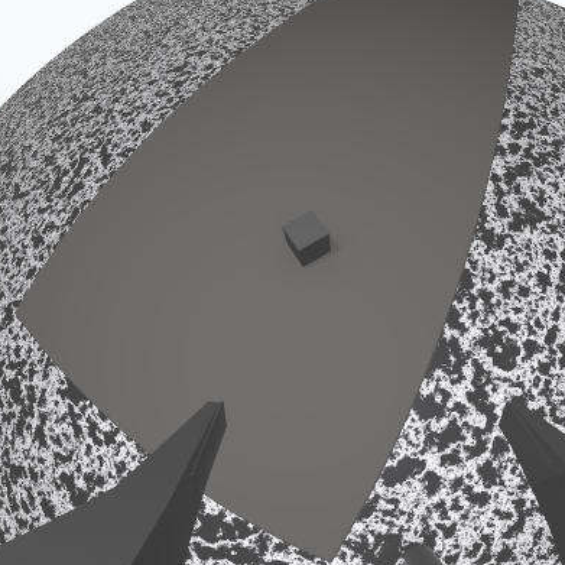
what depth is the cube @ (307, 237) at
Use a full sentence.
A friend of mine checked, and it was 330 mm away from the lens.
The cube @ (307, 237) has a depth from the camera of 330 mm.

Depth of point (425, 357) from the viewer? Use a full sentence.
In camera coordinates, point (425, 357) has a depth of 294 mm.

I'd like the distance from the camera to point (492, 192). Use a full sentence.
The range from the camera to point (492, 192) is 1216 mm.

